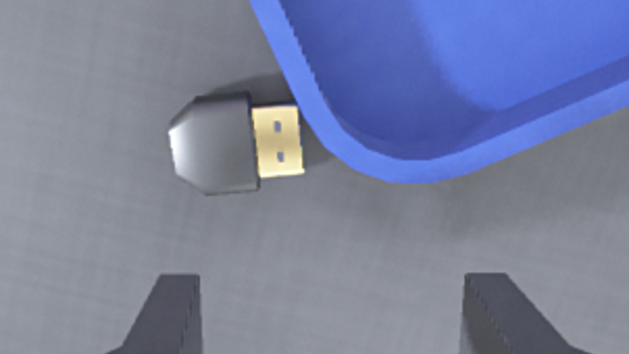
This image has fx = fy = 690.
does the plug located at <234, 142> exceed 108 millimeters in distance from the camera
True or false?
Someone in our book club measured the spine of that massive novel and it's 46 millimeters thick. True.
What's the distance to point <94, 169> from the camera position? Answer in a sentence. Point <94, 169> sits about 163 millimeters away.
